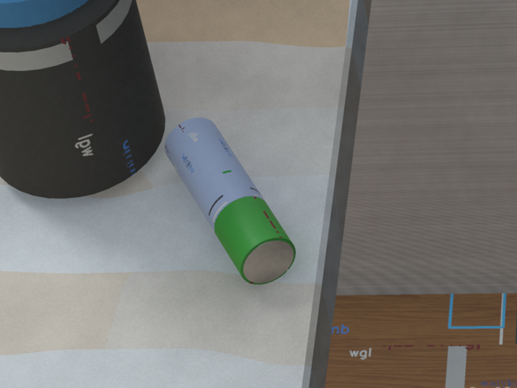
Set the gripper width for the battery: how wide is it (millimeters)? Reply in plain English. Measured across, the battery comes to 21 millimetres.
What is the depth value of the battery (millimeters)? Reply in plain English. The battery sits 795 millimetres from the camera.
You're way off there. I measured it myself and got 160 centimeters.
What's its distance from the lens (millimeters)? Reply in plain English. The battery sits 1600 millimetres from the camera.
